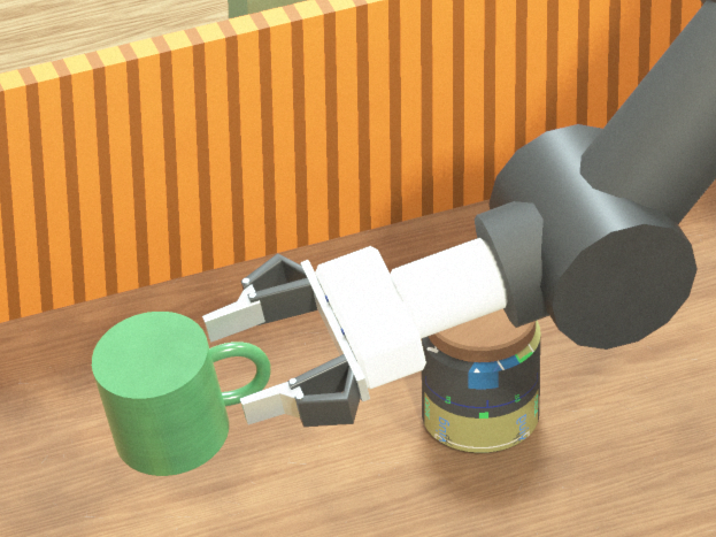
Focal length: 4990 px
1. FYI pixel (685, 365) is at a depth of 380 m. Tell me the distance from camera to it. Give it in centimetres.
380 m can't be right. It looks like about 375 cm.
